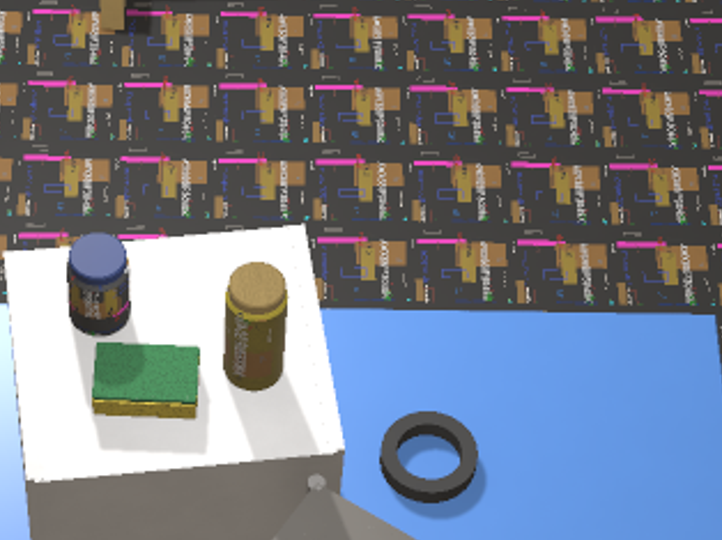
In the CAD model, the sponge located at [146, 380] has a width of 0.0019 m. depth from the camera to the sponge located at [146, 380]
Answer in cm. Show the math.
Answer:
0.0019 m can't be right, so I'll go by the picture.
True size ≈ 10.4 cm
Opposite edges: (95, 378), (196, 382)
Size in the image = √((196 - 95)² + (382 - 378)²) = 101 px
Focal length ≈ 2580 px
Distance from the camera = focal length · true size / size in the image = 2580 · 10.4 / 101 = 265.7 cm
